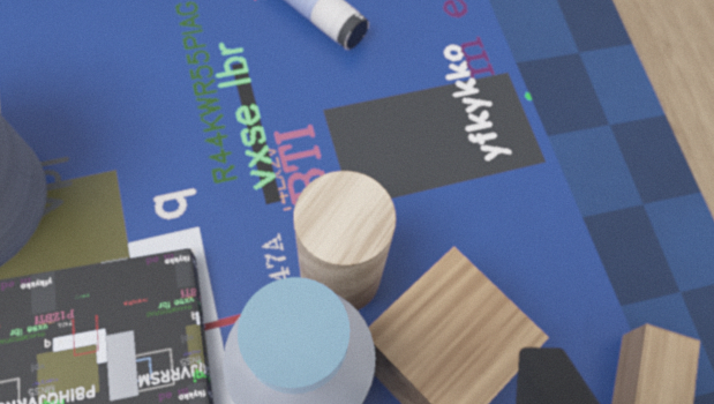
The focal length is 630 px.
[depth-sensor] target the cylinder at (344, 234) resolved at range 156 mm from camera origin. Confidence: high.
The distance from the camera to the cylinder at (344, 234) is 156 mm.
